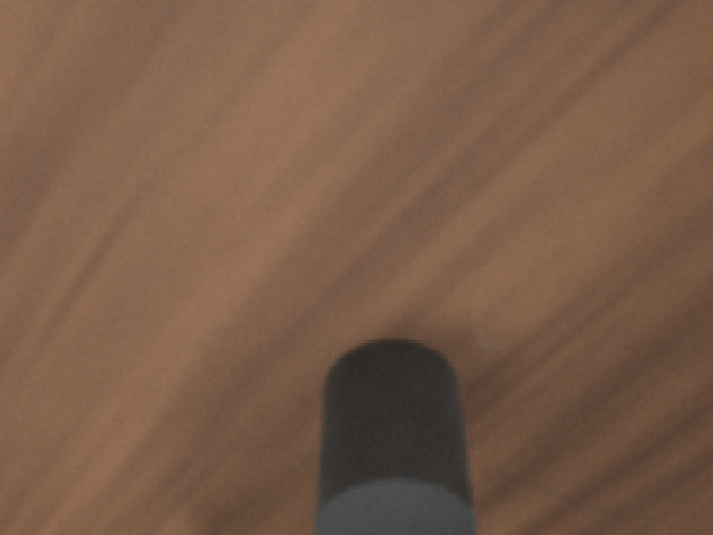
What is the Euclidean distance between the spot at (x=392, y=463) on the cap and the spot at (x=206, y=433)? 35 millimetres
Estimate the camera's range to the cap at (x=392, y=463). 77 millimetres
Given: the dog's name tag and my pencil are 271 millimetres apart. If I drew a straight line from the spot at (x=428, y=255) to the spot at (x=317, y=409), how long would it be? 26 millimetres
